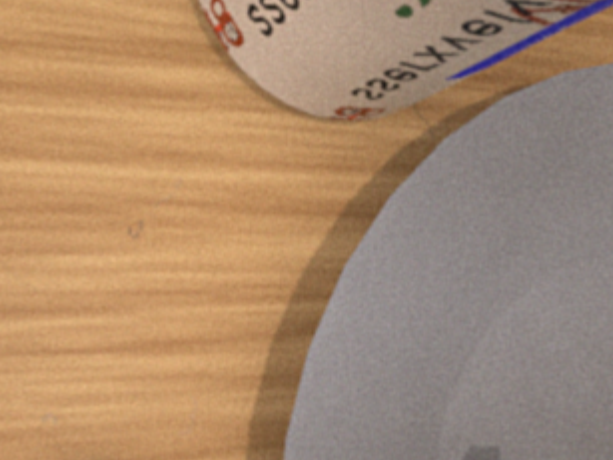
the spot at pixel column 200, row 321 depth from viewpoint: 15.7 cm
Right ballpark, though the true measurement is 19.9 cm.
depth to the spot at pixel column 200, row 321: 19.9 cm
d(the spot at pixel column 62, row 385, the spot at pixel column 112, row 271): 3 cm
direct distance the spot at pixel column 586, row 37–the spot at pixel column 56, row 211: 17.4 cm
